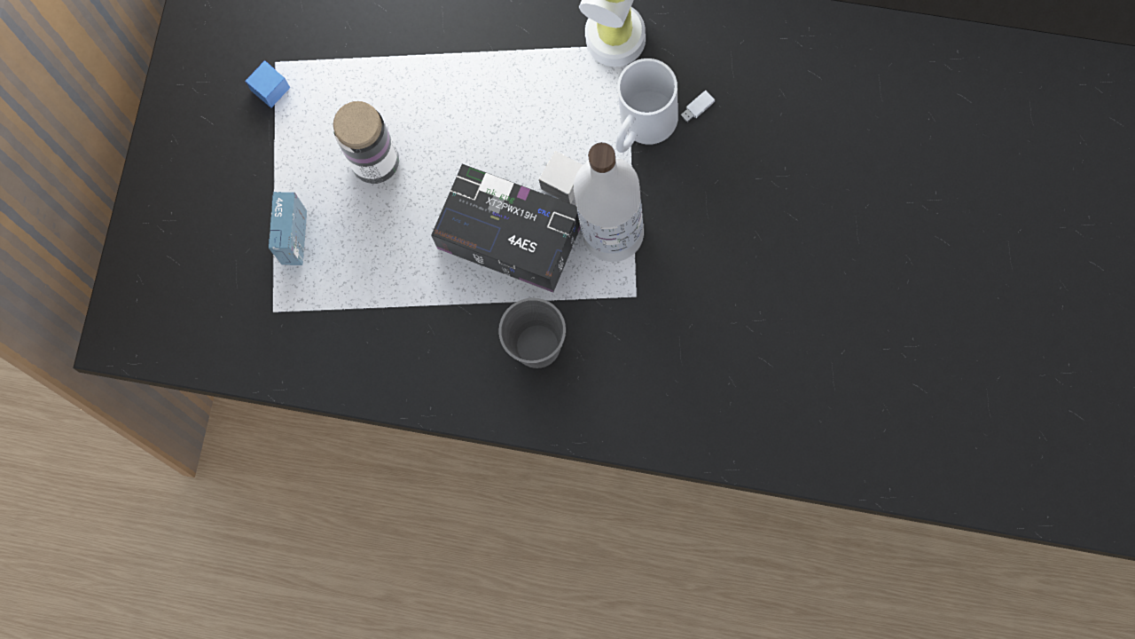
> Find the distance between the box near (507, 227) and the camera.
2.41 m
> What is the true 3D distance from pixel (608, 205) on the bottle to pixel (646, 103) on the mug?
0.28 m
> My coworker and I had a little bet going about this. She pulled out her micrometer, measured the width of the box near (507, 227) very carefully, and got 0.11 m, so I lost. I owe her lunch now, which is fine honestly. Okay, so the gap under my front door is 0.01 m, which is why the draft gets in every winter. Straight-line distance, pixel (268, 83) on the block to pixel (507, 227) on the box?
0.37 m
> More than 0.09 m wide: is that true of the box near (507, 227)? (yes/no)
Yes
